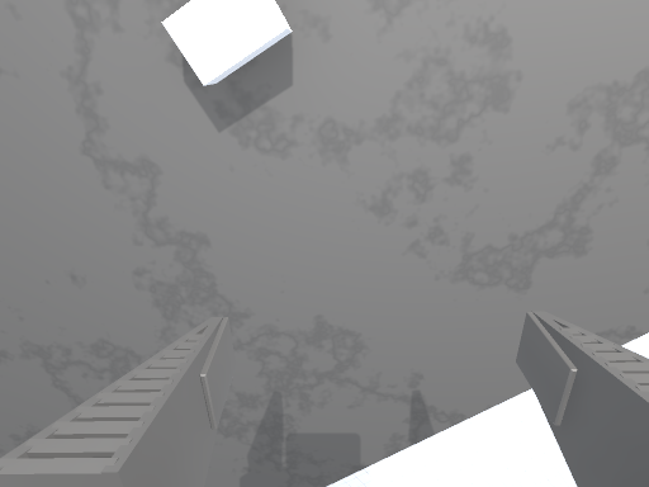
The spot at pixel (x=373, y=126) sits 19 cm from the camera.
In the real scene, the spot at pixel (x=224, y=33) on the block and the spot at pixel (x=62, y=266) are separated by 15.9 cm, point to point.
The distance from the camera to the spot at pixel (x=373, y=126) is 19 cm.
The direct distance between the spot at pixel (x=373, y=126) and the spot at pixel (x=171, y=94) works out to 9.5 cm.
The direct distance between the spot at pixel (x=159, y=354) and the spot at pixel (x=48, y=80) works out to 16.8 cm.
